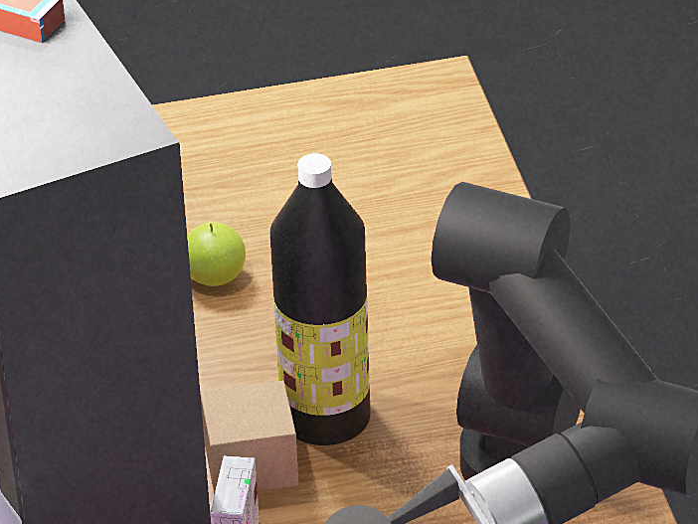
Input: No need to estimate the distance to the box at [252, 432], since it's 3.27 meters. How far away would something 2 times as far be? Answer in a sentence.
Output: Going by the figure you gave, it's 6.54 meters.
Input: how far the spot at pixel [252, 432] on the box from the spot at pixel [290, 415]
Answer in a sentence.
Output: The direct distance between the spot at pixel [252, 432] on the box and the spot at pixel [290, 415] works out to 0.05 meters.
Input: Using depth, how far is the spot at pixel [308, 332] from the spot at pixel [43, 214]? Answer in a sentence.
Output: The 3D distance between the spot at pixel [308, 332] and the spot at pixel [43, 214] comes to 0.5 meters.
